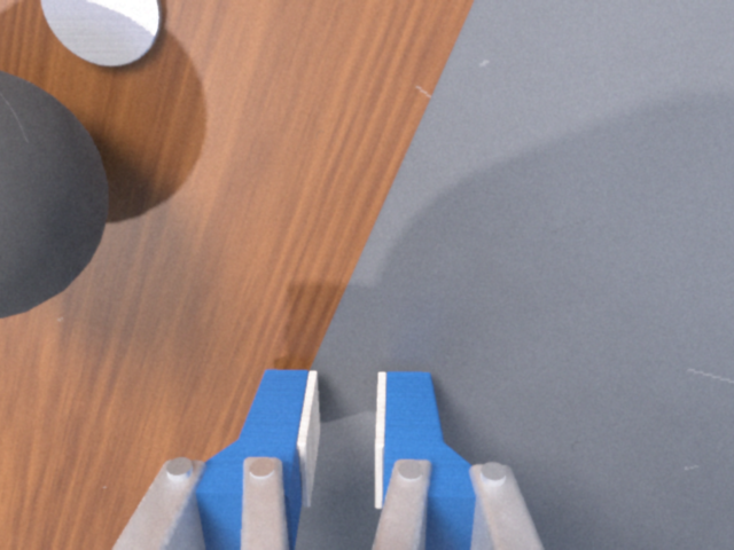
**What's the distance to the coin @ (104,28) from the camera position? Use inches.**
5.2 inches

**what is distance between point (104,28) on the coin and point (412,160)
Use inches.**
2.3 inches

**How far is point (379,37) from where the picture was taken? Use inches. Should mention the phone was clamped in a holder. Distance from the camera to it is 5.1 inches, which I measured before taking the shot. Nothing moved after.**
5.1 inches

